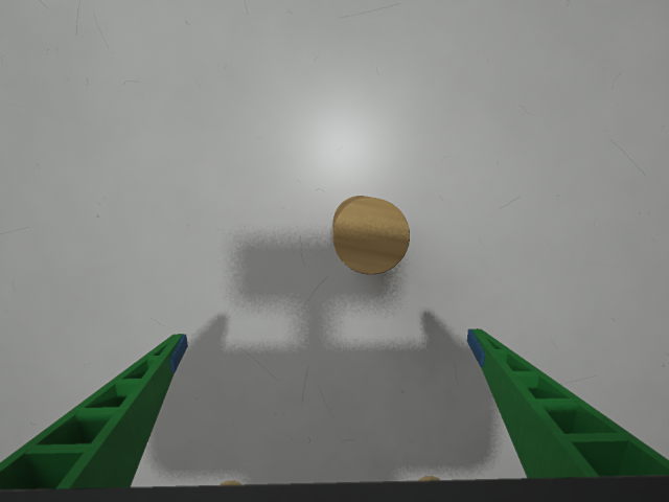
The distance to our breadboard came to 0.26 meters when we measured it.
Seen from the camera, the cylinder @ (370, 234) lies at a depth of 0.189 meters.
